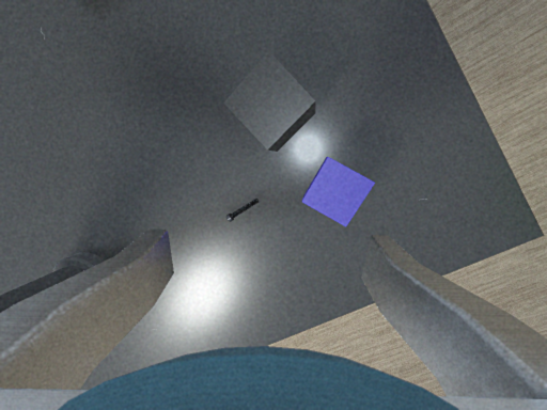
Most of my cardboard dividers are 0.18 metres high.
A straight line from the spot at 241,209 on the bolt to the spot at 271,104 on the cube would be 0.121 metres long.
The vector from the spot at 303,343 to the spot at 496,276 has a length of 0.99 metres.
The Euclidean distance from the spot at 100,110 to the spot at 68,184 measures 0.11 metres.
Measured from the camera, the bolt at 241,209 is 0.276 metres away.
